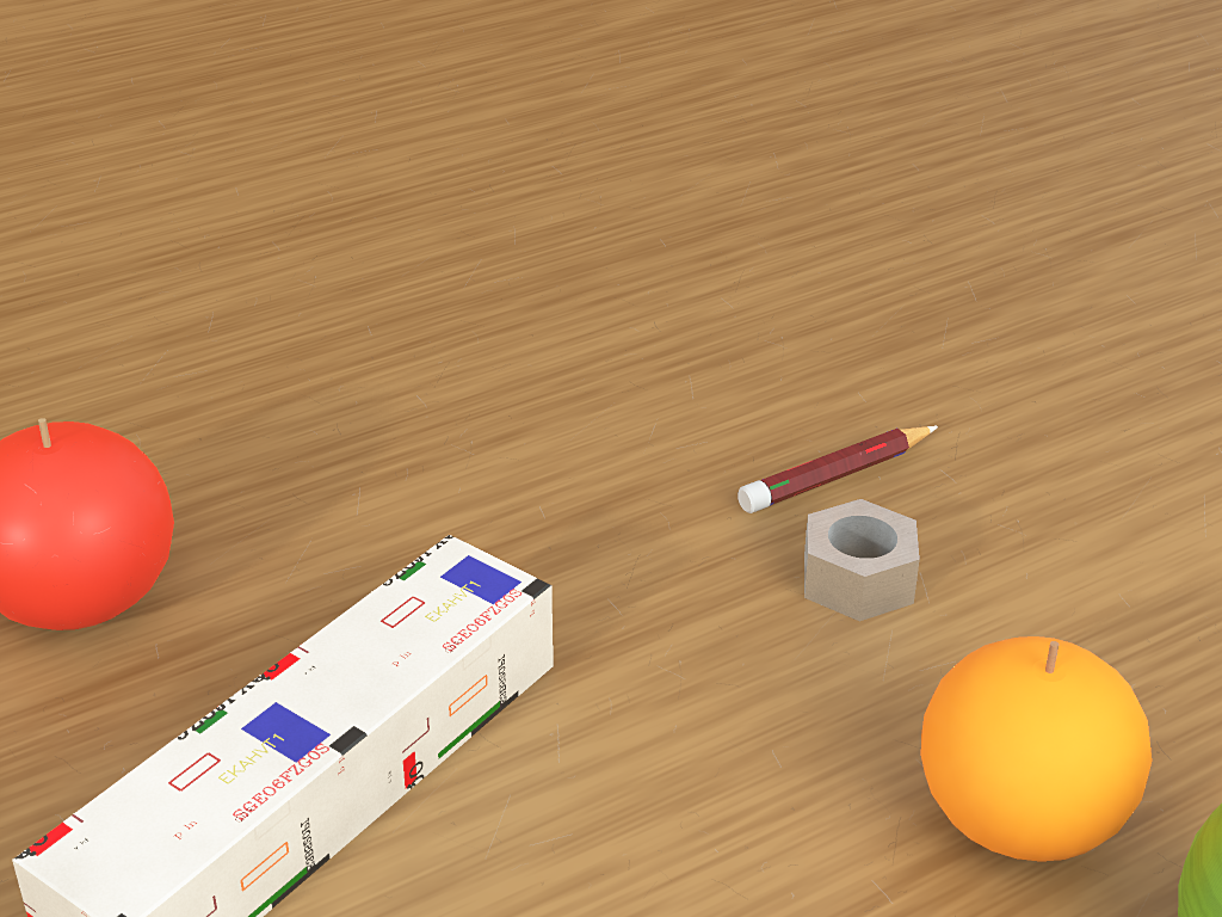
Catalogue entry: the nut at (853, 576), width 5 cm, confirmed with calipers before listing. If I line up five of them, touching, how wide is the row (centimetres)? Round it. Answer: 25
